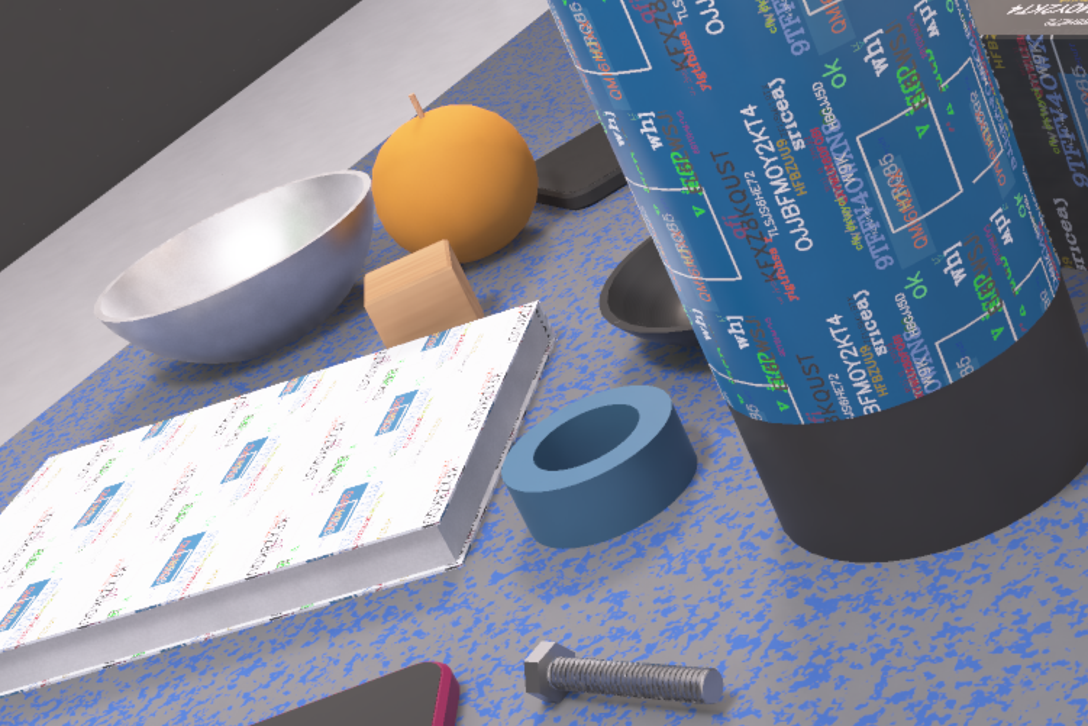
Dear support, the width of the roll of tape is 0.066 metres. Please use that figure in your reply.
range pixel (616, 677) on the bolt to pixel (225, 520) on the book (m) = 0.263
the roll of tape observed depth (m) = 0.634
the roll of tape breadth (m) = 0.066
